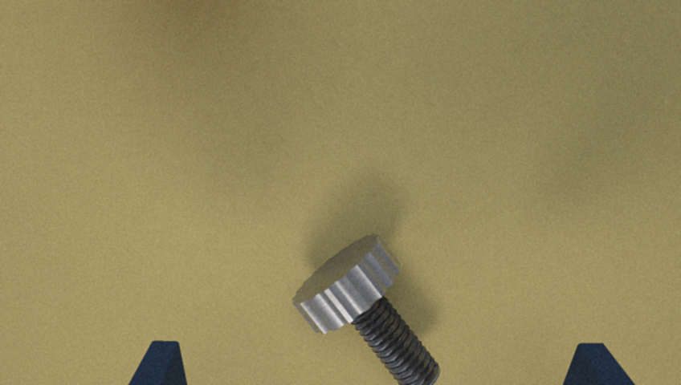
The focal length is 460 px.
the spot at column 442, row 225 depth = 177 millimeters.
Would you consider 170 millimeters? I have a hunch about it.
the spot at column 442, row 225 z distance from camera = 177 millimeters.
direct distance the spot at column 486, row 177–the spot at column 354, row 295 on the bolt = 71 millimeters.
